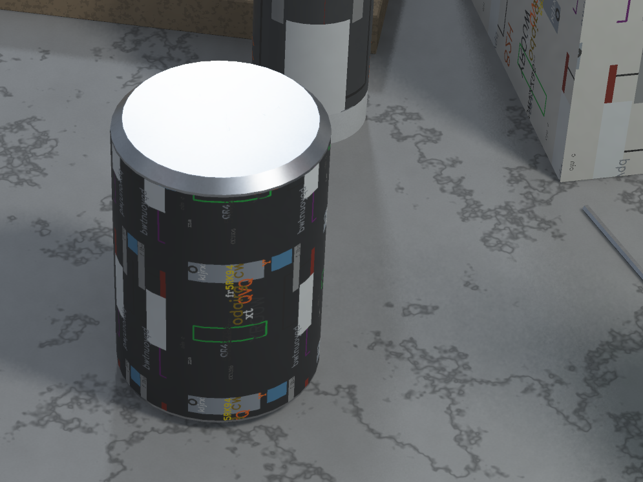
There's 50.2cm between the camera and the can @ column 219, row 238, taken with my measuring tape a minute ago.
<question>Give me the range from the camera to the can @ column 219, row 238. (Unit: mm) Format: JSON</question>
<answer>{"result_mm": 502}</answer>
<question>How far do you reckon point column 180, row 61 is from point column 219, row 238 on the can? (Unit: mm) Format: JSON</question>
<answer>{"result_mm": 178}</answer>
